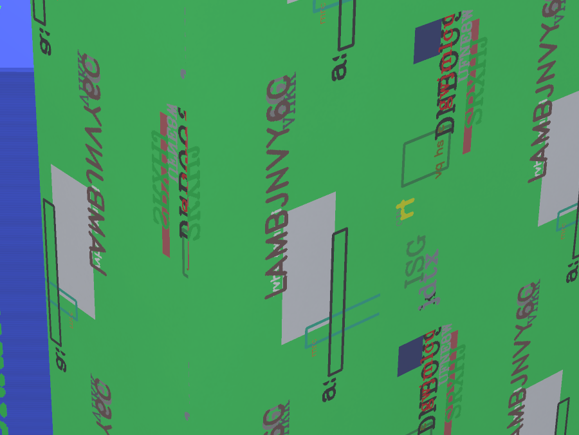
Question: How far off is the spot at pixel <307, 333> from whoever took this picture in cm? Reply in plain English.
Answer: 43cm, roughly.

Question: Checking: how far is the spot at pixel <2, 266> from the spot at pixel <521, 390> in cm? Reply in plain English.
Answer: Close to 13.7cm.

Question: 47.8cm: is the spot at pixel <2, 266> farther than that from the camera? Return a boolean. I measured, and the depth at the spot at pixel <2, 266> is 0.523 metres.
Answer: true

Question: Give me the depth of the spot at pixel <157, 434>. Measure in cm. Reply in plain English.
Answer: 42.8cm.

